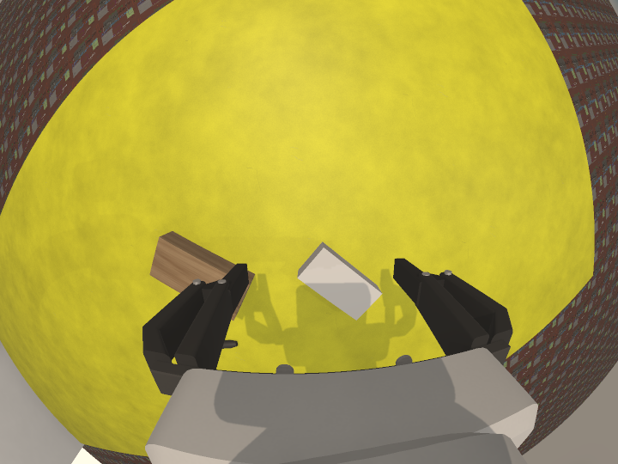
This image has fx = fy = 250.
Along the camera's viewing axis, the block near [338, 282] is 8 in out.
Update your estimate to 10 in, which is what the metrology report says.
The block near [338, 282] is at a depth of 10 in.
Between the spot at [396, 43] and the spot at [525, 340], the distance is 20.8 in.
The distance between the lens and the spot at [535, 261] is 10.9 in.
